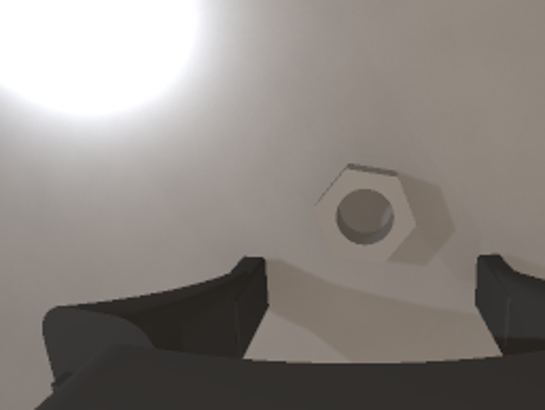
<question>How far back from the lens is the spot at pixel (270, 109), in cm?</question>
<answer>Roughly 14.4 cm.</answer>
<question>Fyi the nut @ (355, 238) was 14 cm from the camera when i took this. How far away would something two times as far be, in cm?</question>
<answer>28 cm.</answer>
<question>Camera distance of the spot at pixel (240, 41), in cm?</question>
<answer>Roughly 14.5 cm.</answer>
